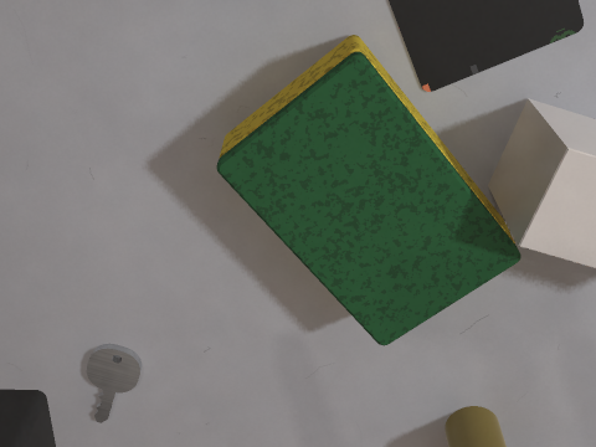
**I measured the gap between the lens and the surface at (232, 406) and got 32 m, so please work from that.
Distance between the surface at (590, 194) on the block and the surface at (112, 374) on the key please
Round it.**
I'd say 19 cm.

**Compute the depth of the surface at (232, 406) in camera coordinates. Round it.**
I think there's been a mix-up: it looks like 32 cm, not 32 m.

